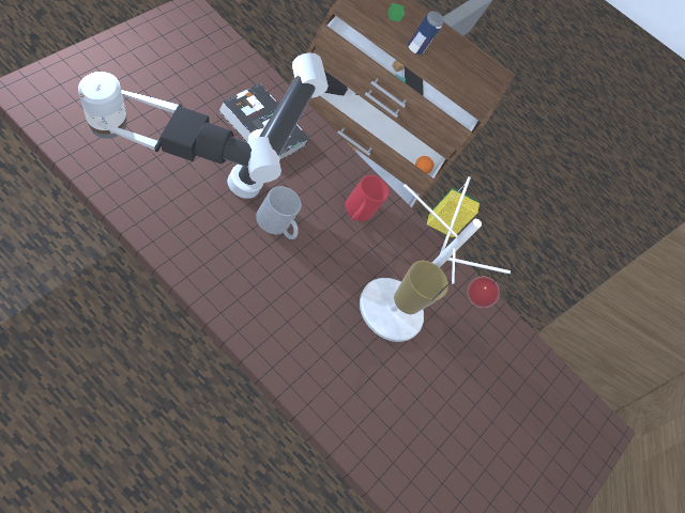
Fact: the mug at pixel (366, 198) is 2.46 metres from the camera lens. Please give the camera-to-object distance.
2.46 metres

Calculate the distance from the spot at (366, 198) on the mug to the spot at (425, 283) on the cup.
approximately 0.35 metres

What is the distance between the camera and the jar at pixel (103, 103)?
approximately 1.96 metres

